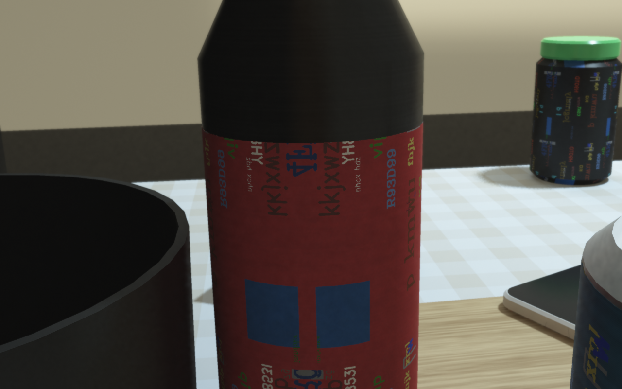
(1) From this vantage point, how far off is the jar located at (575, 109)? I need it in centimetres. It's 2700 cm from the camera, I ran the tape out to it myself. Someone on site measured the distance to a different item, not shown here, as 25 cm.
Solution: 2700 cm can't be right. It looks like about 56.4 cm.
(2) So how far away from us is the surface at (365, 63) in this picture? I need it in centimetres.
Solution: around 18 cm
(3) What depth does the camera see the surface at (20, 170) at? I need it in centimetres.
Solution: around 351.9 cm
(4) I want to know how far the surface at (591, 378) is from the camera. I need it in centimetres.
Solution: around 10.4 cm
